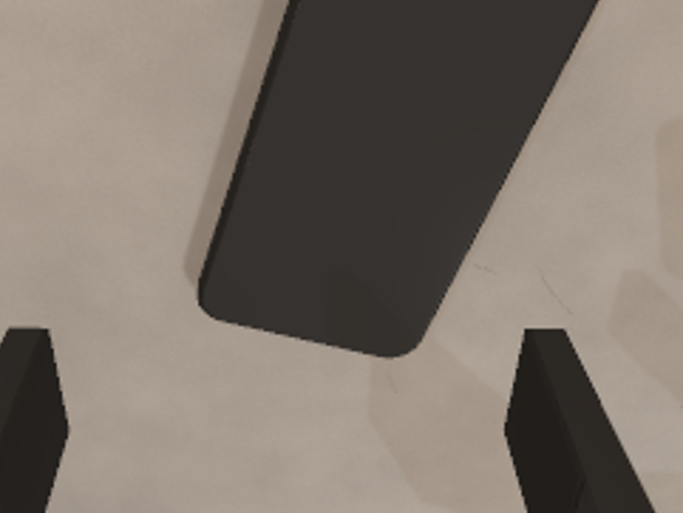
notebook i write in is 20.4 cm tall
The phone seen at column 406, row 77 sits 19.9 cm from the camera.
